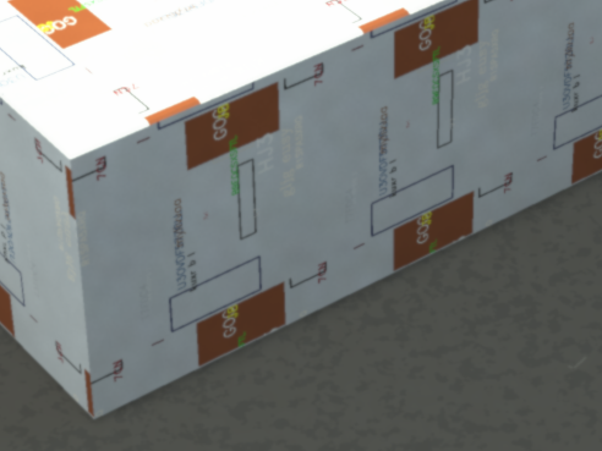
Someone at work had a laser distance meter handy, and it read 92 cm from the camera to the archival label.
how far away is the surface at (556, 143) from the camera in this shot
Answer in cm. That's 78.4 cm.
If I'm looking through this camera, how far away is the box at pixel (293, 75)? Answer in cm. About 69.5 cm.
